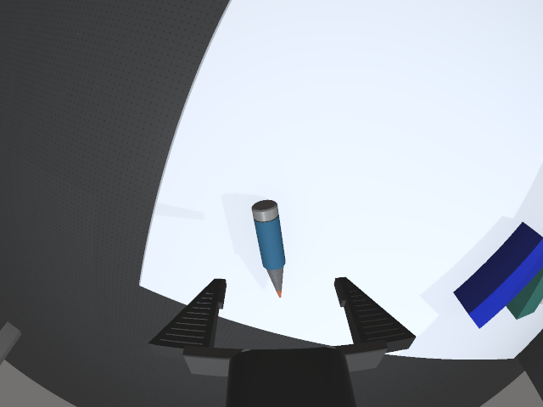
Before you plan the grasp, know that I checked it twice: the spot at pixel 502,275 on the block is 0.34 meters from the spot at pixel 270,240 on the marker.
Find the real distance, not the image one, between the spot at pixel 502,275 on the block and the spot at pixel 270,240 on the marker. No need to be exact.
0.34 meters.

